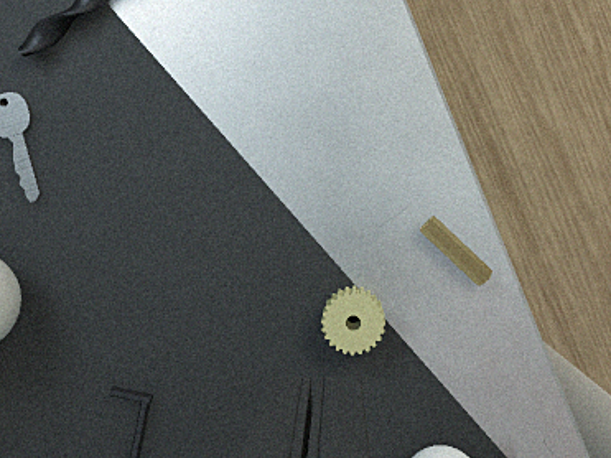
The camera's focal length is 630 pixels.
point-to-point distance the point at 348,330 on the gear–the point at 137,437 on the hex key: 4.4 in
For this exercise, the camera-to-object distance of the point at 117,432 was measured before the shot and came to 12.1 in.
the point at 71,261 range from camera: 12 in
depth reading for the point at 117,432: 12.1 in
